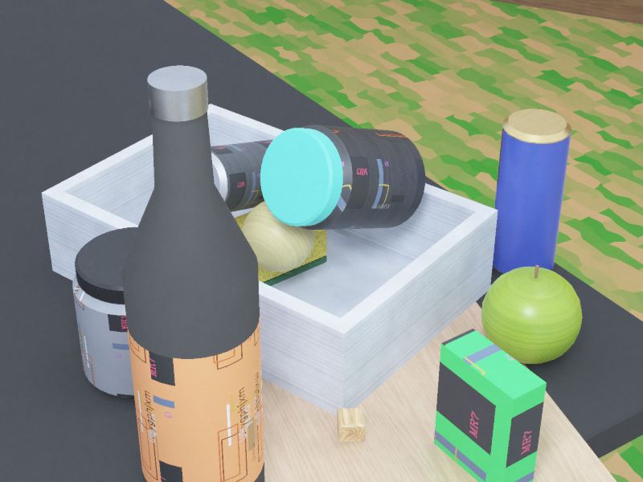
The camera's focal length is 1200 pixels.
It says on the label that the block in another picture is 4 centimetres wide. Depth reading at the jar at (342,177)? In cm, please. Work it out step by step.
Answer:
Physical size ≈ 7.4 cm
Edges: (342, 127), (342, 228)
Apparent size = 228 - 127 = 101 px
Distance from the camera = focal length * physical size / apparent size = 1200 * 7.4 / 101 = 87.9 cm
